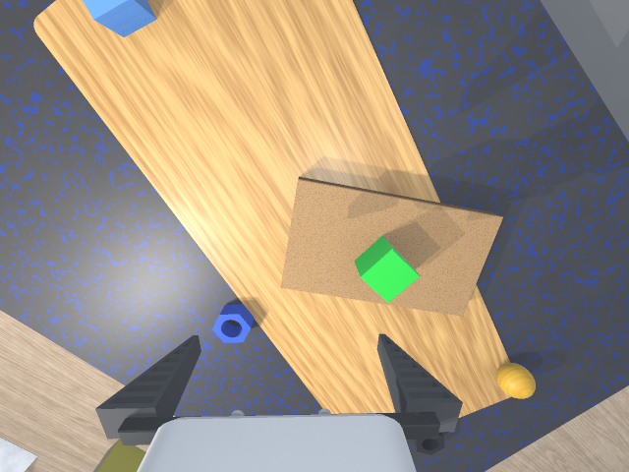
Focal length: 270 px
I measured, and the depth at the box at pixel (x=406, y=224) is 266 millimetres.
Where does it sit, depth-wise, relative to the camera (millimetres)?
266

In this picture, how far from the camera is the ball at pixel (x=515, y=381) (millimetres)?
319

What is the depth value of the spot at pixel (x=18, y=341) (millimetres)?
1246

